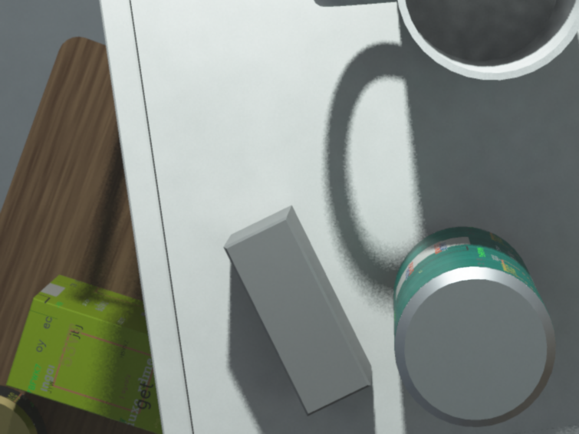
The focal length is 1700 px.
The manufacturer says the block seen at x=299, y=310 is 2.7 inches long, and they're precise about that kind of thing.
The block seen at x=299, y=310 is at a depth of 23.3 inches.
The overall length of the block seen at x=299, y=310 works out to 2.7 inches.
